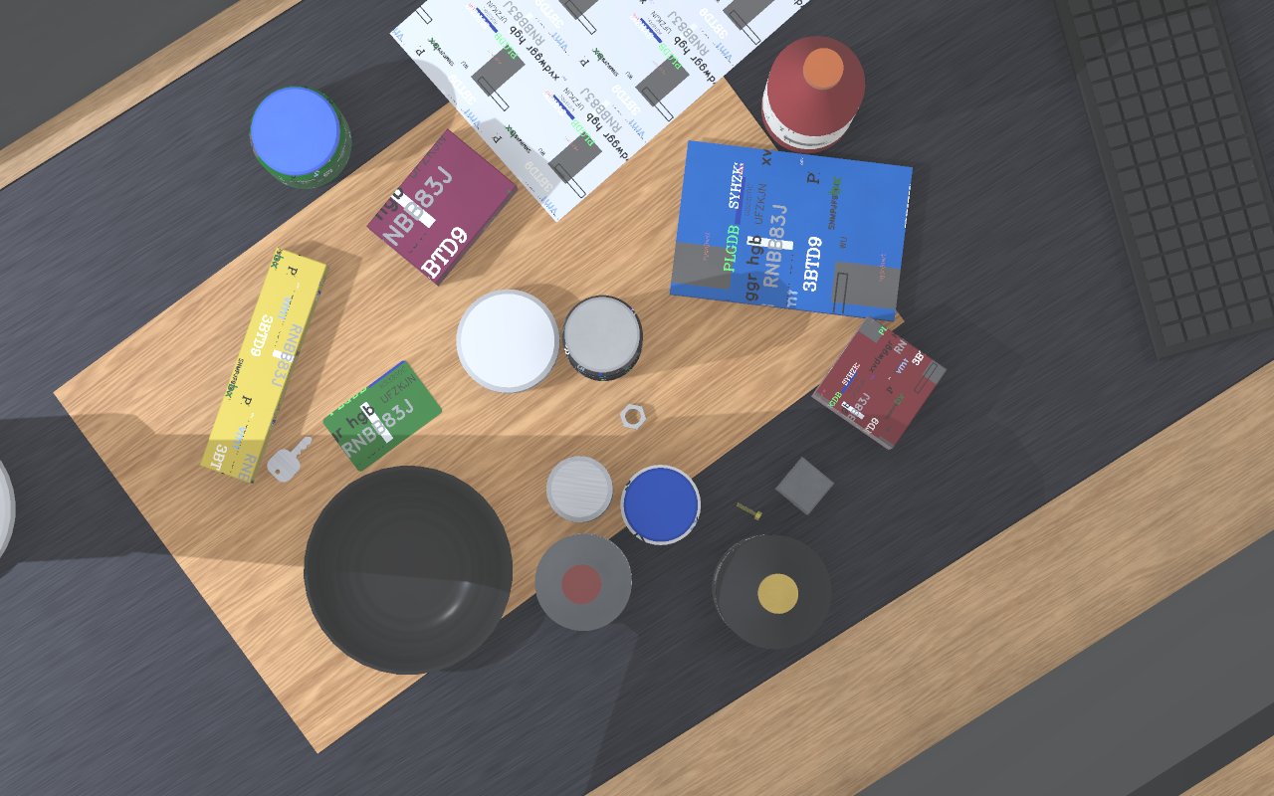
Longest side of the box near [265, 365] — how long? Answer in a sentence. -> Along its longest axis, the box near [265, 365] measures 0.19 m.
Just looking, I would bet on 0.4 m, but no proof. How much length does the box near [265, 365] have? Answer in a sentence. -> The span of the box near [265, 365] along its longest direction is 0.19 m.
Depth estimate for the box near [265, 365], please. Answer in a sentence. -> The box near [265, 365] sits 3.39 m from the camera.
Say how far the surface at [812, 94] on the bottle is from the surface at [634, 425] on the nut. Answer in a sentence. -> From the surface at [812, 94] on the bottle to the surface at [634, 425] on the nut it is 0.37 m.
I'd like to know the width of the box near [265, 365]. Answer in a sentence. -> Measured across, the box near [265, 365] comes to 0.05 m.
